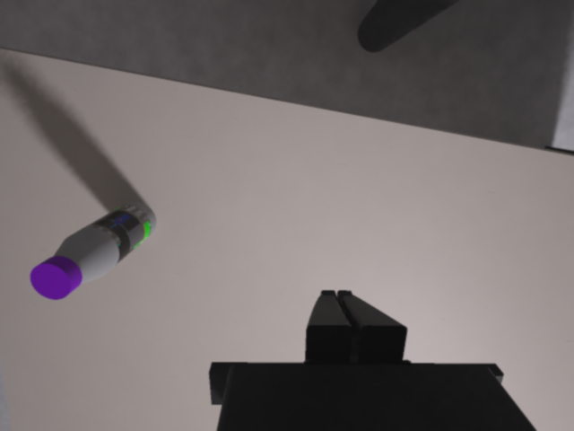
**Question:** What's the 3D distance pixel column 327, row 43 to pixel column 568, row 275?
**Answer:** approx 725 mm

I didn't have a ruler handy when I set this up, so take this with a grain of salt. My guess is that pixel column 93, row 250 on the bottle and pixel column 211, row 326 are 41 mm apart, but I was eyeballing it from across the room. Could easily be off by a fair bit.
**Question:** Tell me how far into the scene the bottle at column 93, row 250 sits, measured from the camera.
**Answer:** Depth: 262 mm.

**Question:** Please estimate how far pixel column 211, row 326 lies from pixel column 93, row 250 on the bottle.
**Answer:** 193 mm or so.

